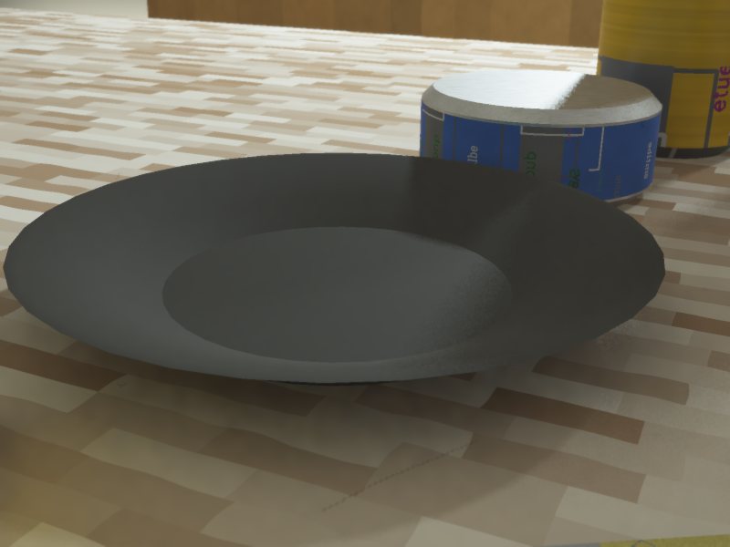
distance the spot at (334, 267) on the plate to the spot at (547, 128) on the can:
9.1 cm.
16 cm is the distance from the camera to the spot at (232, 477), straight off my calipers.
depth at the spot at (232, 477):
16 cm.
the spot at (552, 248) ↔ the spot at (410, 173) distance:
6.6 cm.
